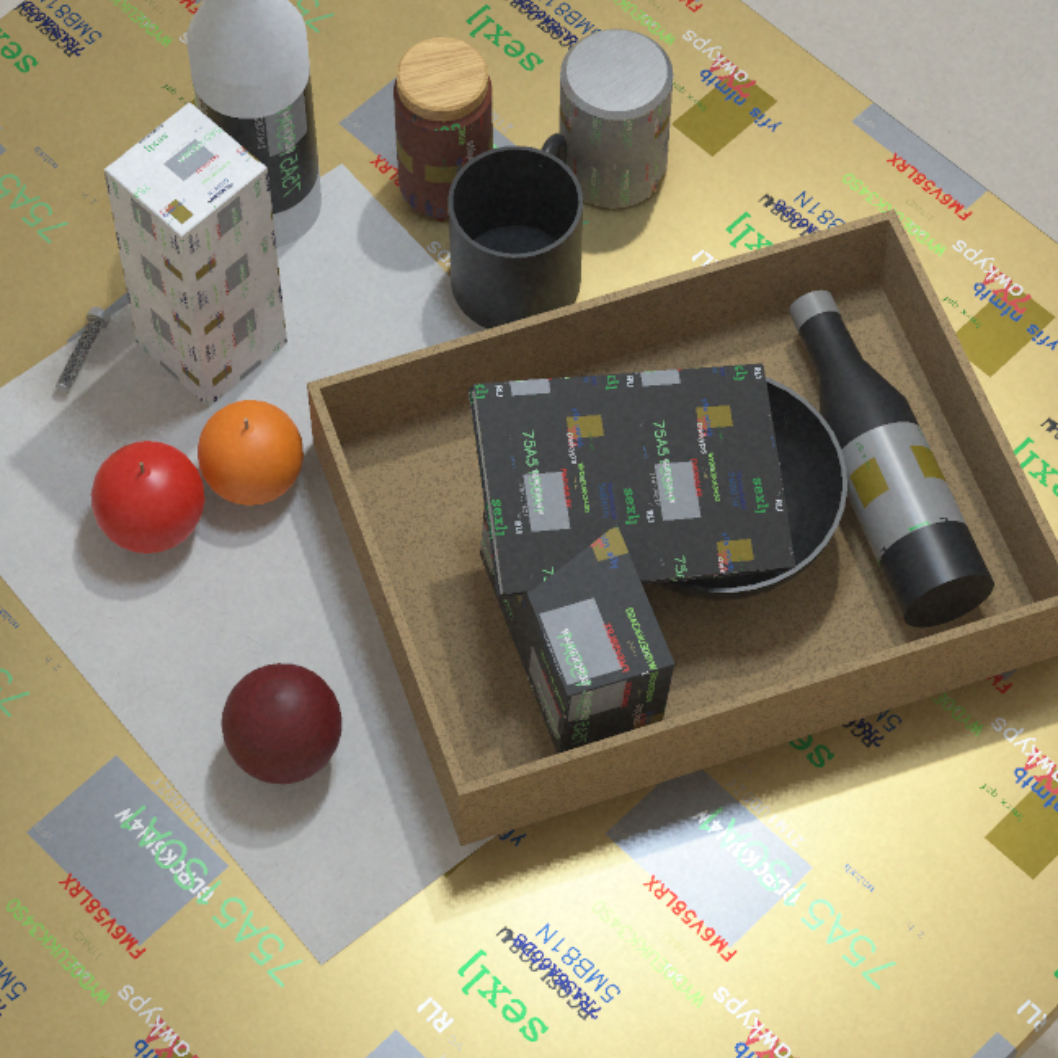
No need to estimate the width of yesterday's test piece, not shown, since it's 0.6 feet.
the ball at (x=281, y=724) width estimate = 0.2 feet
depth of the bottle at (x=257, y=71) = 6.8 feet
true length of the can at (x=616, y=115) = 0.4 feet
